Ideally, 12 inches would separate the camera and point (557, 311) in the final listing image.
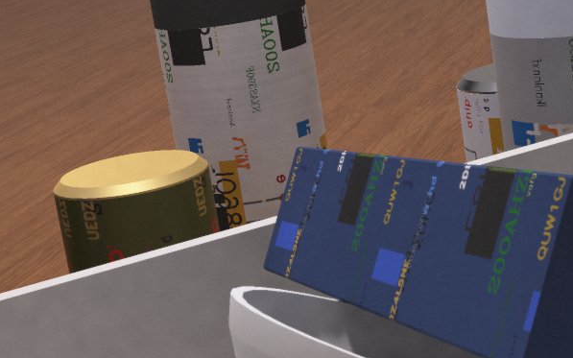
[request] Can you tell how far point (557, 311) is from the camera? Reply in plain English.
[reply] Around 12.5 inches.
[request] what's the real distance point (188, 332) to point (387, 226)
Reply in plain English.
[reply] I'd say 5.7 inches.
